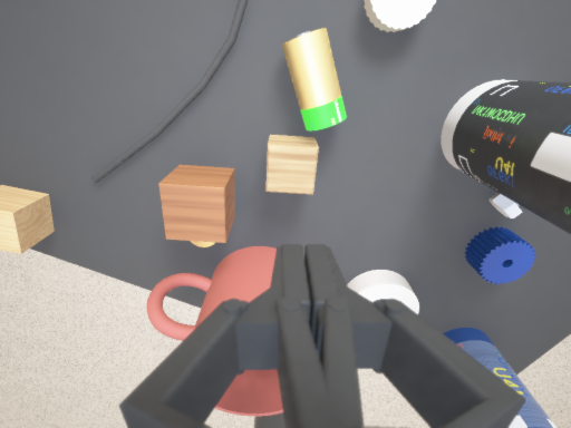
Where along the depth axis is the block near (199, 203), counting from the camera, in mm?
180 millimetres.
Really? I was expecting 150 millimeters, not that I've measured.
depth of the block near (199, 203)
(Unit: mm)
180 millimetres.
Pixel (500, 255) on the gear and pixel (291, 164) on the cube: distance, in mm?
175 millimetres.
